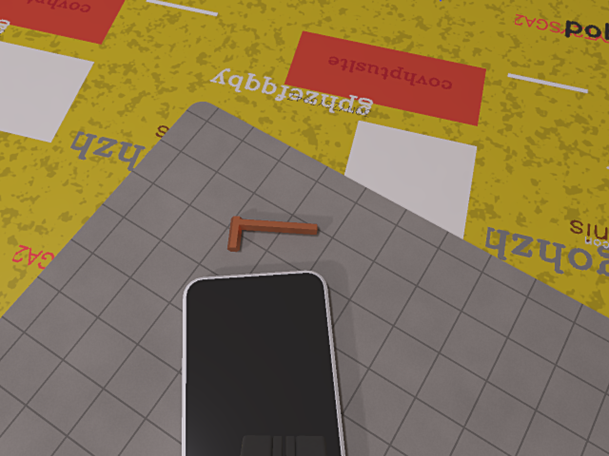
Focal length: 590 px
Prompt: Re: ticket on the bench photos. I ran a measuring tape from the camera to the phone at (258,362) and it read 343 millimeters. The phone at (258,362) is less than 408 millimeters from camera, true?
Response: yes

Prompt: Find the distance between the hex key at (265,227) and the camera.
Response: That's 385 millimeters.

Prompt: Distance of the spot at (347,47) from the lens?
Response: That's 464 millimeters.

